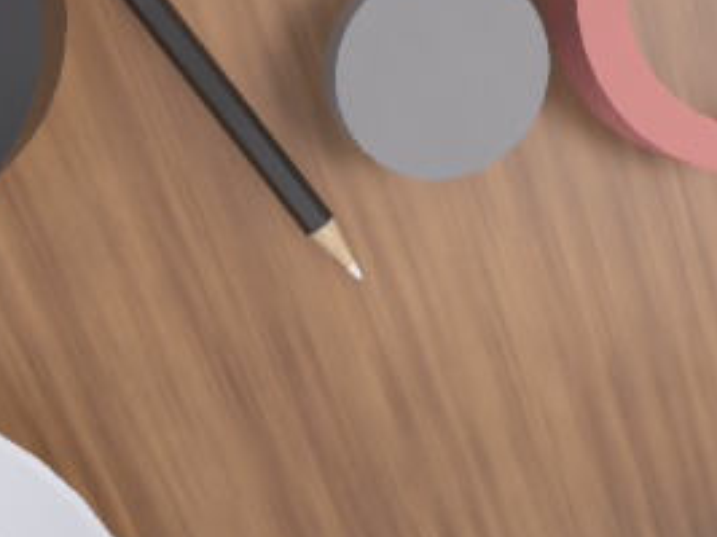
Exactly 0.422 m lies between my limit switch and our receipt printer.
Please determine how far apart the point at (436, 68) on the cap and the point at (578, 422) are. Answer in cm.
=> 11.6 cm.
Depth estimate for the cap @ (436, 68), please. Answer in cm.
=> 27.2 cm.
